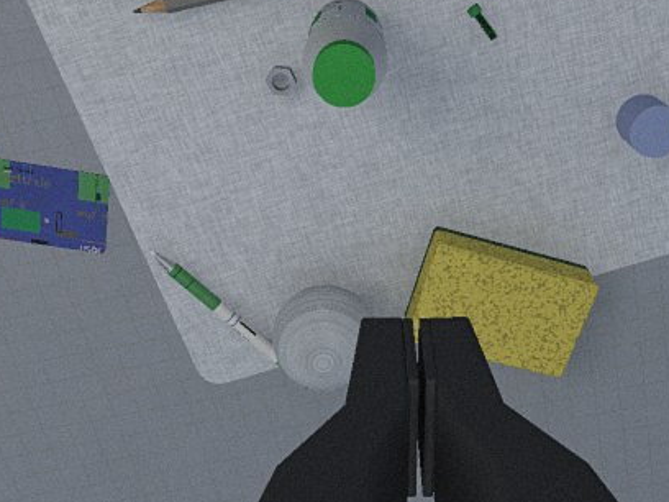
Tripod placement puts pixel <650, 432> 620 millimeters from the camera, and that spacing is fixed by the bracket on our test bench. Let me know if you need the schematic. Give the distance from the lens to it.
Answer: The depth of pixel <650, 432> is 620 millimeters.
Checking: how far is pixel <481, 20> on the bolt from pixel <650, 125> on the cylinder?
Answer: The vector from pixel <481, 20> on the bolt to pixel <650, 125> on the cylinder has a length of 116 millimeters.
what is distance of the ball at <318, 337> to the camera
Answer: The ball at <318, 337> has a depth from the camera of 525 millimeters.
